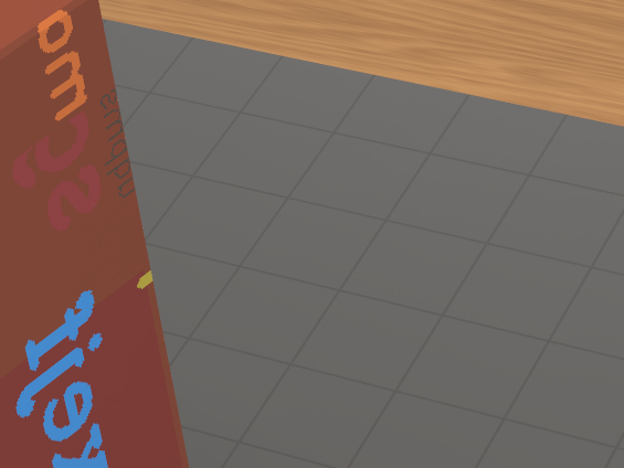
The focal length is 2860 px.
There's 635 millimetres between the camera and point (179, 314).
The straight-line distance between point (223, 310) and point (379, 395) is 46 millimetres.
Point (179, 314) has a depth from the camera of 635 millimetres.
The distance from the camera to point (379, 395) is 609 millimetres.
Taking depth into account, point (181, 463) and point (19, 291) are 69 millimetres apart.
